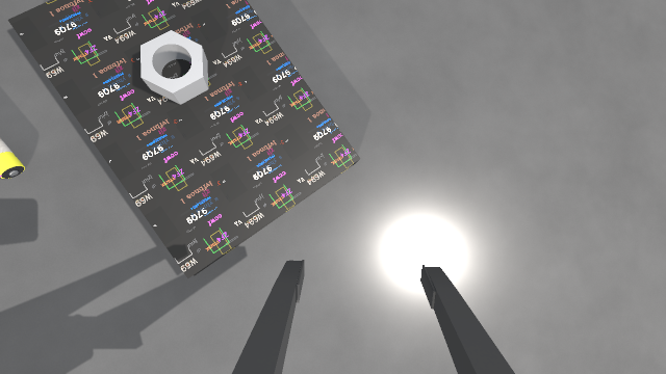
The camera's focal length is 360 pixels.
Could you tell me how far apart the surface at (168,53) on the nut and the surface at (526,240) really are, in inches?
12.4
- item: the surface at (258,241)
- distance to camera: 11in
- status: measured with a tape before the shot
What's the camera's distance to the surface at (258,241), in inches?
11
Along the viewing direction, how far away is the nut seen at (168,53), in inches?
10.1
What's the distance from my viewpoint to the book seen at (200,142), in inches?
10.3
